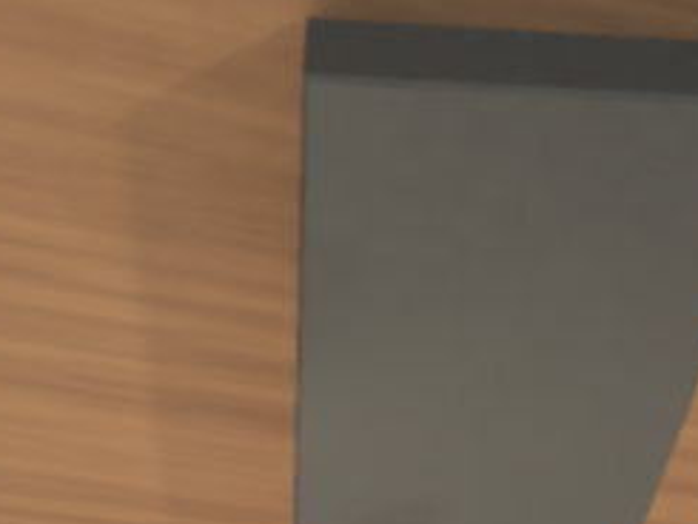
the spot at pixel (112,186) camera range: 6 inches
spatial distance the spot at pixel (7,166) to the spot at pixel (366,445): 3 inches
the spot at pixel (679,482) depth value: 7 inches
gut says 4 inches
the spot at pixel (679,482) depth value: 7 inches
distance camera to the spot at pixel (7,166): 6 inches
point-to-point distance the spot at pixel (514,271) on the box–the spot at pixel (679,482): 3 inches
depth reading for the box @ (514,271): 5 inches
